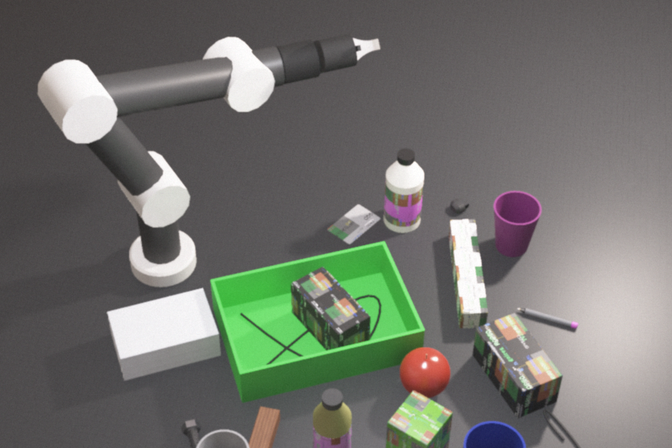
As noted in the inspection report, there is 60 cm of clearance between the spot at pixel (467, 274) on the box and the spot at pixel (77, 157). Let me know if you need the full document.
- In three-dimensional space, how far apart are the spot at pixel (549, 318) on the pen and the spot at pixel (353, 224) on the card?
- ~30 cm
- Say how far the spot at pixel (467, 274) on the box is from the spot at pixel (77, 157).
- 60 cm
